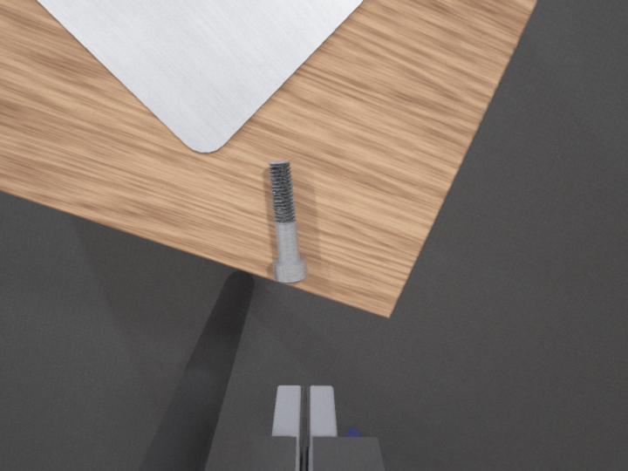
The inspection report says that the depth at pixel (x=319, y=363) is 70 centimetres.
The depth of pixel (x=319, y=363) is 70 centimetres.
